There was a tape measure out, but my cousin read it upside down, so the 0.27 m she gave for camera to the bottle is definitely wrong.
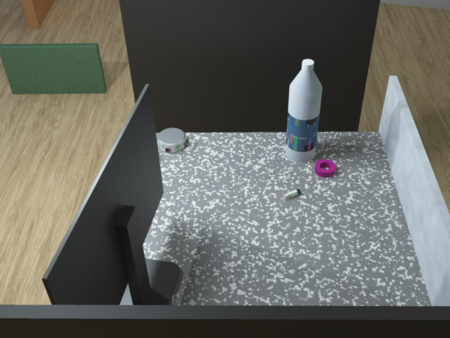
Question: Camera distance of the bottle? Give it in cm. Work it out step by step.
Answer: True size ≈ 8.5 cm
Edges: (288, 109), (319, 111)
Size in pixels = √((319 - 288)² + (111 - 109)²) = 31 px
Focal length ≈ 560 px
Depth = focal length × true size / size in pixels = 560 × 8.5 / 31 = 153.5 cm
